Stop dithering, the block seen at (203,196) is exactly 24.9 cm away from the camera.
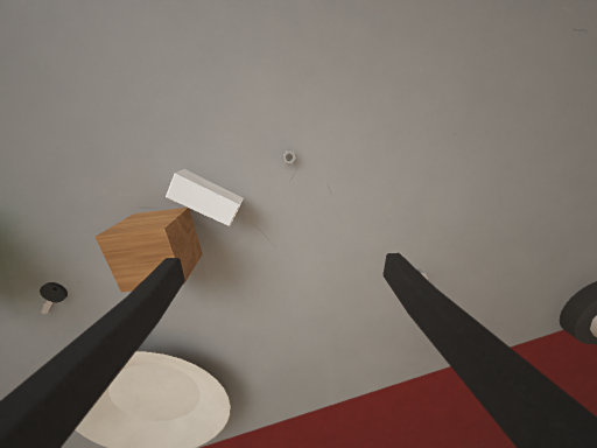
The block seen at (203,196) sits 24.9 cm from the camera.
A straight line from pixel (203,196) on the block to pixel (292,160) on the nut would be 10.4 cm long.
